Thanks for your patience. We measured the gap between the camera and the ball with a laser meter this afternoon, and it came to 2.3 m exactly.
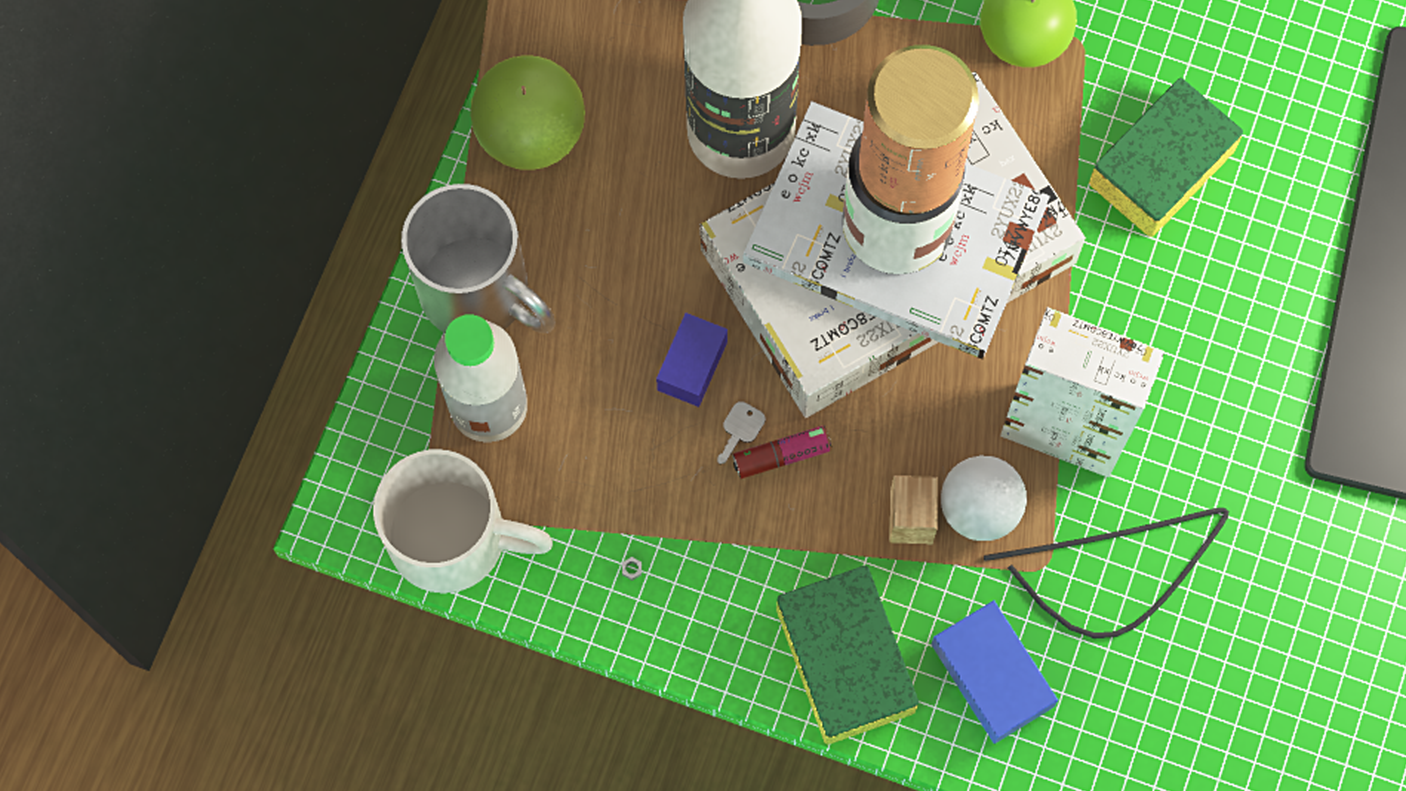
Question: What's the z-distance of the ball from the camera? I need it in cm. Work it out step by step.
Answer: Depth ≈ 230.0 cm (as stated)
No estimate is needed, so the answer is 230.0 cm.
